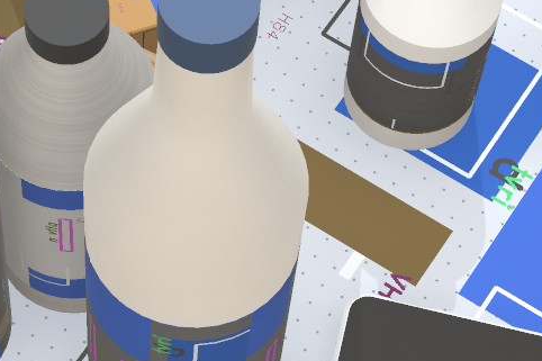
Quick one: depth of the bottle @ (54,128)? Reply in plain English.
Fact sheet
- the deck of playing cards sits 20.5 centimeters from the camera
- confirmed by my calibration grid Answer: About 79.6 centimeters.
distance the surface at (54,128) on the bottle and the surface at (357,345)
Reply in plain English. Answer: Roughly 18.5 centimeters.
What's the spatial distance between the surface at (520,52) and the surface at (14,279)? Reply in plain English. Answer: Approximately 25 centimeters.
